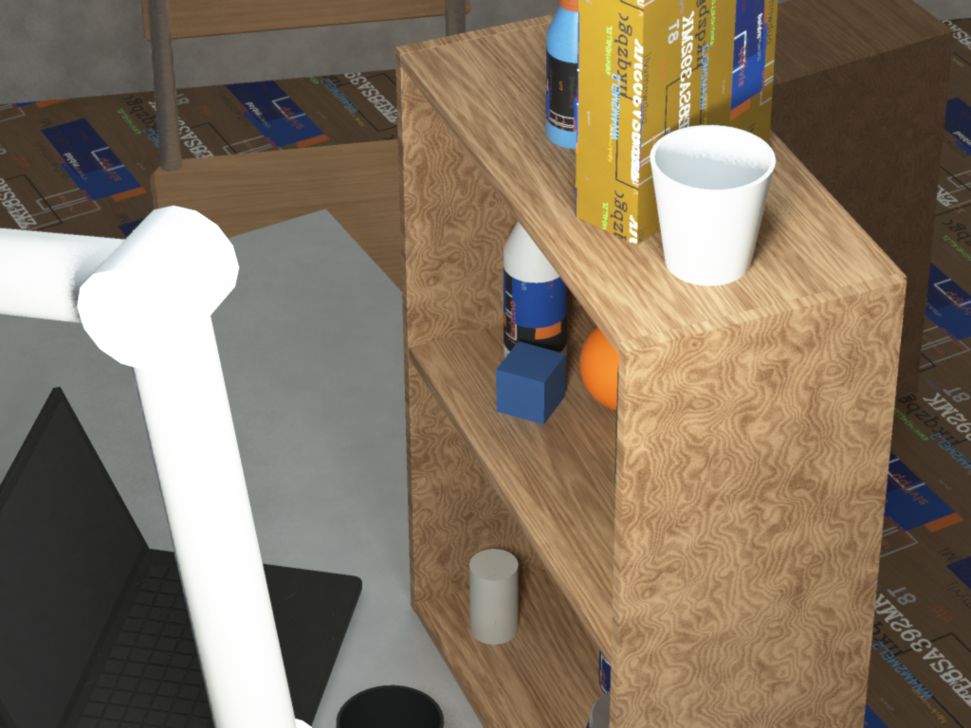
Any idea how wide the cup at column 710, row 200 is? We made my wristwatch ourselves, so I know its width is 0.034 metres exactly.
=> 0.08 metres
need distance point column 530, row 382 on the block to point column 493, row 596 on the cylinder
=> 0.28 metres
